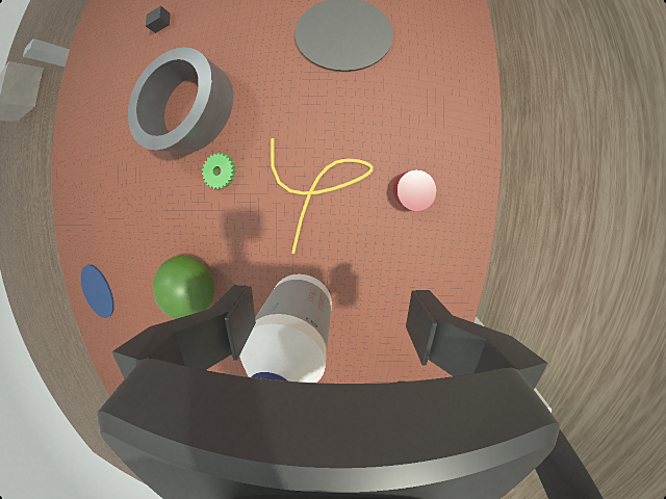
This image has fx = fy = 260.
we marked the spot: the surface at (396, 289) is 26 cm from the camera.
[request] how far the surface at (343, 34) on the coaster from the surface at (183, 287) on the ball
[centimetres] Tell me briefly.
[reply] I get 28.7 cm.
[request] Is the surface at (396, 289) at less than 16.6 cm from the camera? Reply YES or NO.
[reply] NO
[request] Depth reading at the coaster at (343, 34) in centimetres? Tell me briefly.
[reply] The camera is 19.2 cm from the coaster at (343, 34).
